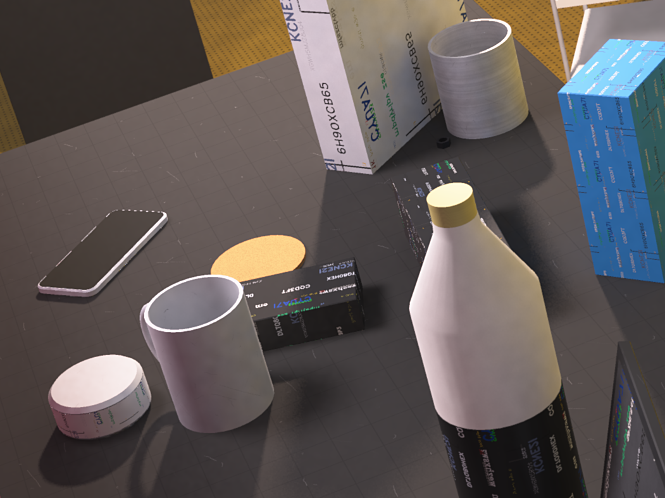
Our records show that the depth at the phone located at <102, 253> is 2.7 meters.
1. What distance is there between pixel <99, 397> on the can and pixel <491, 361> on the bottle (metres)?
~0.68 meters
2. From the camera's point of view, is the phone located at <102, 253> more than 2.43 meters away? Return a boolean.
true
